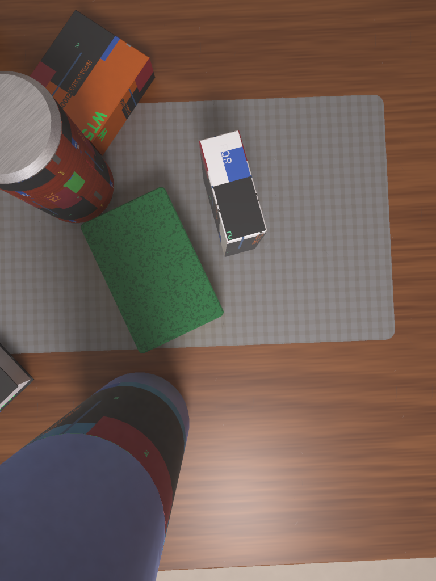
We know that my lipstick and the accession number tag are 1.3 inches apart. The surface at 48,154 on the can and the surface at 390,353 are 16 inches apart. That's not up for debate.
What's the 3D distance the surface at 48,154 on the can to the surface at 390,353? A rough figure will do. 16 inches
